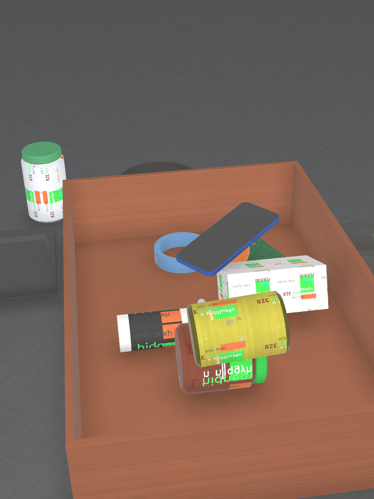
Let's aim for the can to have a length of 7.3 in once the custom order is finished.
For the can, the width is 2.8 in.
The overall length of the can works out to 4.4 in.
